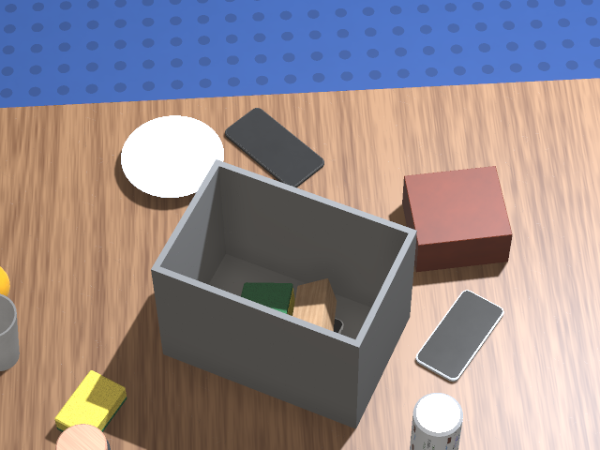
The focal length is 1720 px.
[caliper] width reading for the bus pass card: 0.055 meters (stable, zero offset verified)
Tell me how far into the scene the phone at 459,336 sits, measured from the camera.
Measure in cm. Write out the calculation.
True size ≈ 6.9 cm
Endpoints: (440, 322), (479, 349)
Size in the image = √((479 - 440)² + (349 - 322)²) = 47 px
Distance = focal length · true size / size in the image = 1720 · 6.9 / 47 = 252.5 cm
